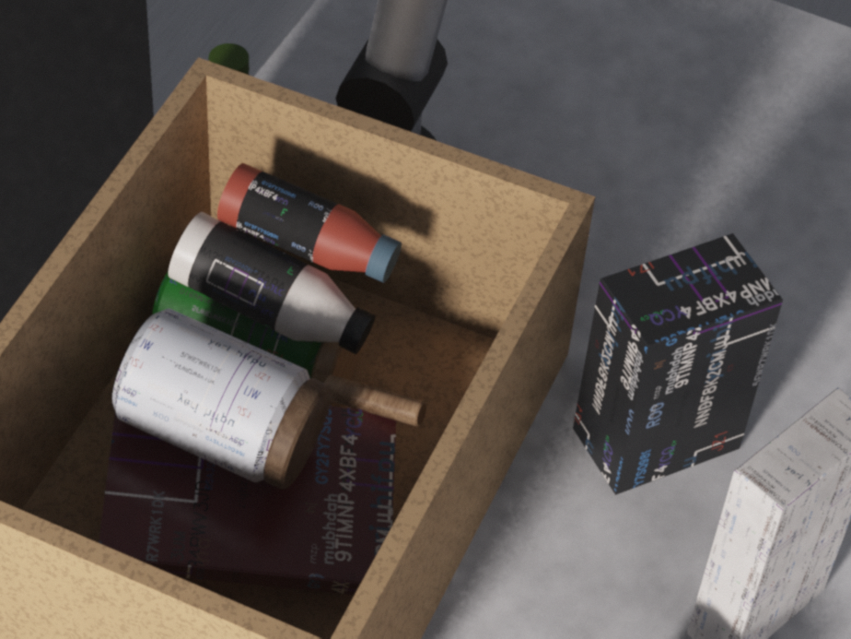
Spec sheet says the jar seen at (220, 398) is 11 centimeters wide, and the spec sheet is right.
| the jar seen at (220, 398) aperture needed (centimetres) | 11 |
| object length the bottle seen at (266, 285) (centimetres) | 20 |
